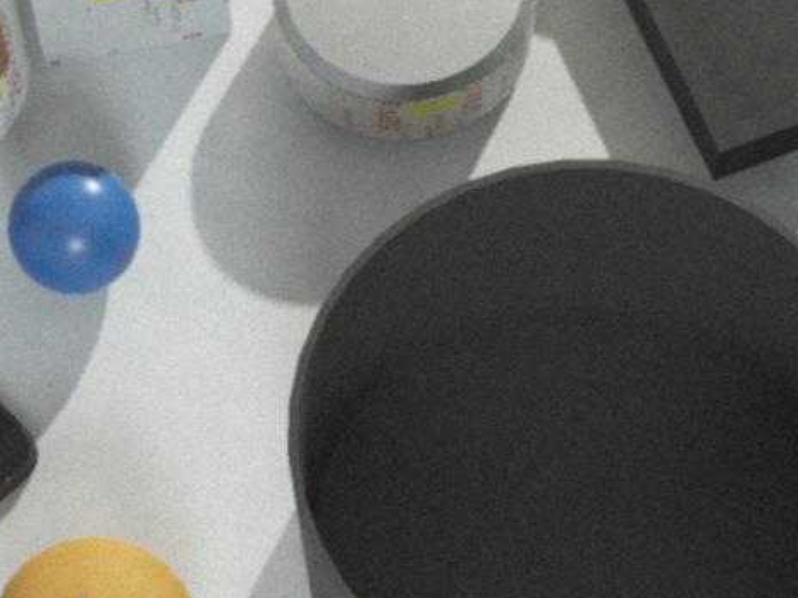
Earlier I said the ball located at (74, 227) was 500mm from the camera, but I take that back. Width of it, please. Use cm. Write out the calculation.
Depth ≈ 90.6 cm
Edges: (27, 274), (121, 181)
Apparent span = √((121 - 27)² + (274 - 181)²) = 132 px
Focal length ≈ 2880 px
Physical span = depth · apparent span / focal length = 90.6 · 132 / 2880 = 4.2 cm
